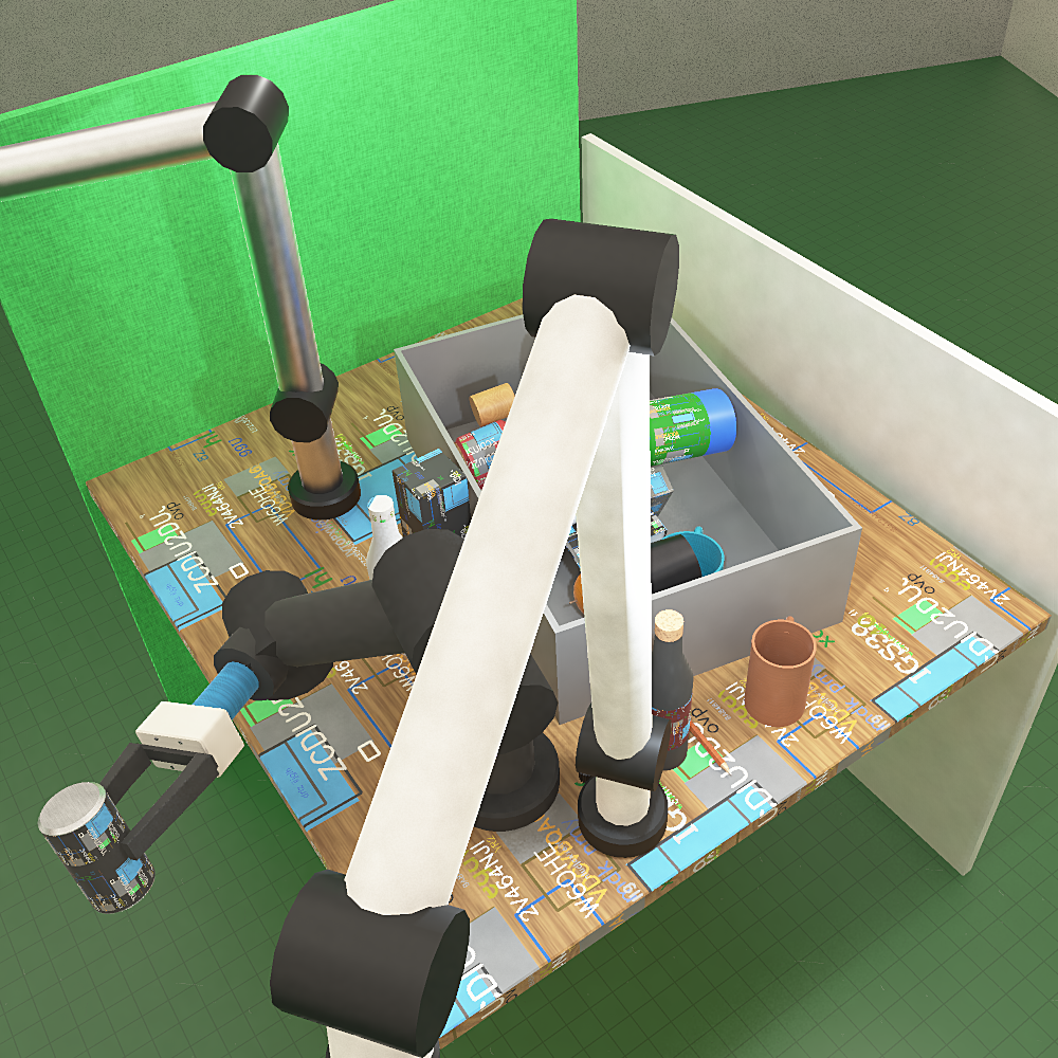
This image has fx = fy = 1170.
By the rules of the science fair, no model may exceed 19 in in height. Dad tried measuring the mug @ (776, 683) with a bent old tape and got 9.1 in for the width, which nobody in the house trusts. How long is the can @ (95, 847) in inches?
Approximately 5.2 in
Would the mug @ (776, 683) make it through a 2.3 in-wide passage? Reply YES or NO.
NO
